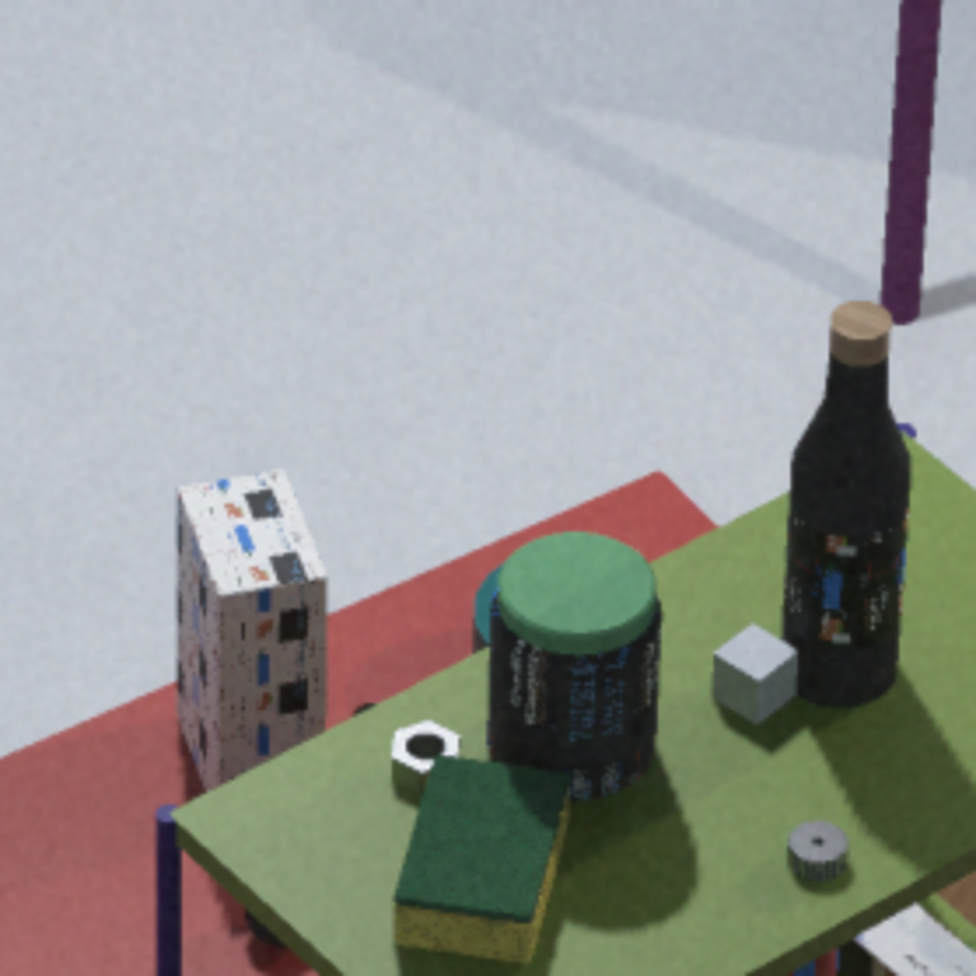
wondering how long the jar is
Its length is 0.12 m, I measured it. 0.12 m
